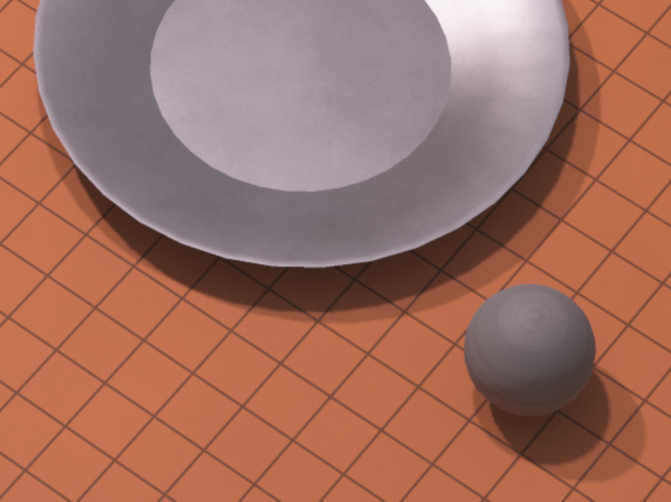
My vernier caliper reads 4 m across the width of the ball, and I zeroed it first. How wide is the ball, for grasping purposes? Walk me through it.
4 m can't be right, so I'll go by the picture.
Distance ≈ 119.7 cm
Endpoints: (464, 350), (595, 350)
Size in pixels = 595 − 464 = 131 px
Focal length ≈ 3710 px
True size = distance × size in pixels / focal length = 119.7 × 131 / 3710 = 4.2 cm
